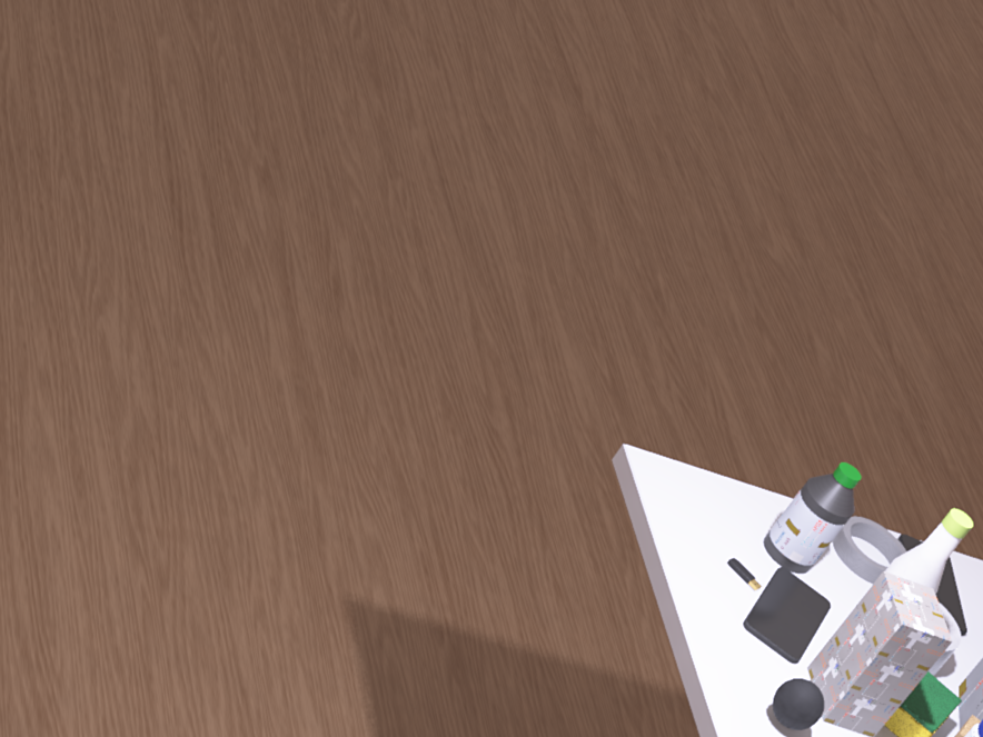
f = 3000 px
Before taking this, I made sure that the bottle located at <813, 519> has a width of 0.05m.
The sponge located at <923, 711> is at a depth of 2.66m.
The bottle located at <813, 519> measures 0.05m across.
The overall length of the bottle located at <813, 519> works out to 0.12m.
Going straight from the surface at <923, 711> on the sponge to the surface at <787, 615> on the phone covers 0.15m.
